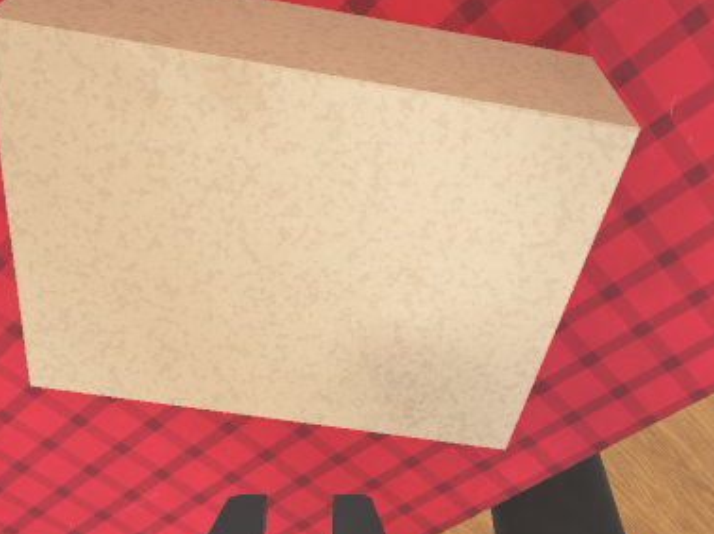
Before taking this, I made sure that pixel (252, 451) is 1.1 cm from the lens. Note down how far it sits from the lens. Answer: Roughly 31.9 cm. The 1.1 cm figure must have the wrong number or unit.
